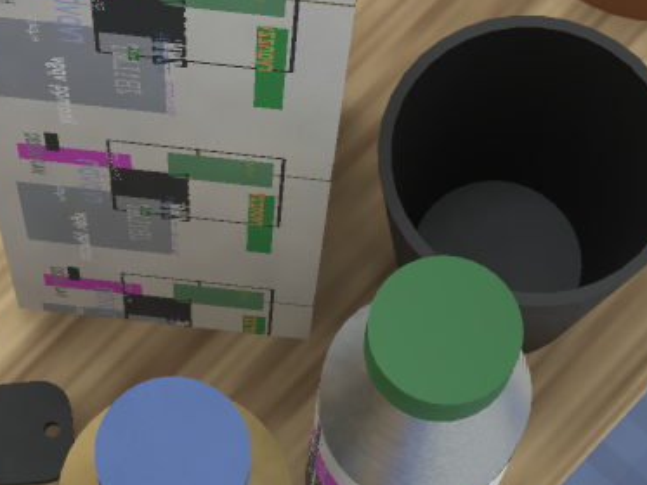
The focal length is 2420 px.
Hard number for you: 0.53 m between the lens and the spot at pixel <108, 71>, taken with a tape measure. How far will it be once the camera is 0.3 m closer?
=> It works out to 0.23 m.
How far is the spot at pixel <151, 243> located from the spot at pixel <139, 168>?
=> It comes to 0.055 m.
